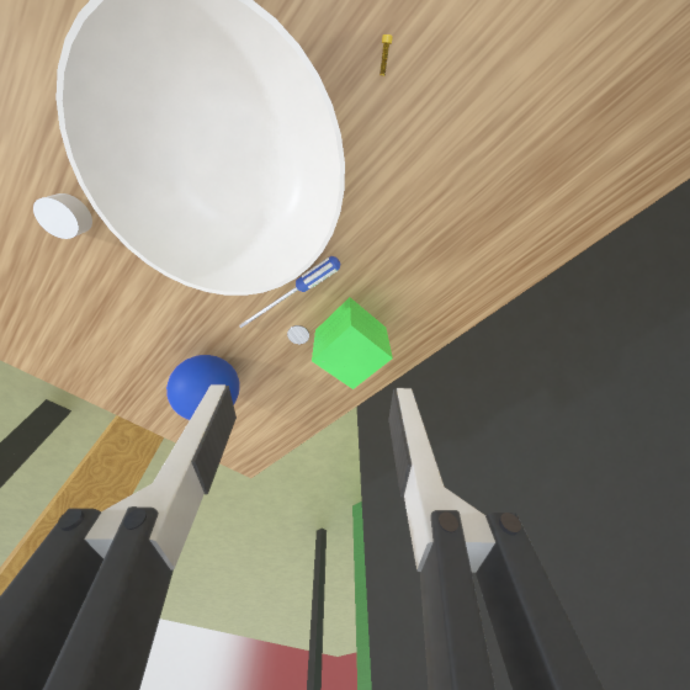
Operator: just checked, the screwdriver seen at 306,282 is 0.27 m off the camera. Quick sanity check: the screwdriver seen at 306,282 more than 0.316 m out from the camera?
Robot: no
